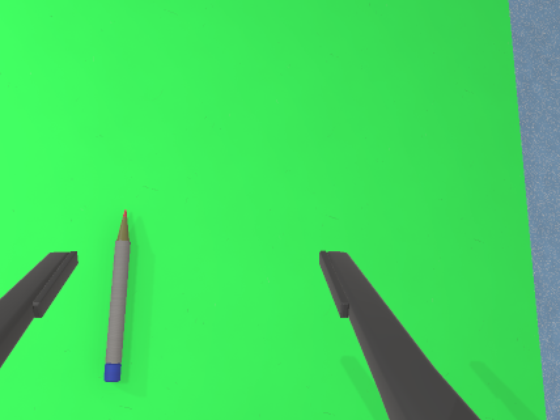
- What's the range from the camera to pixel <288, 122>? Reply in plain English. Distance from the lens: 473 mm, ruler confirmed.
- It's 473 mm.
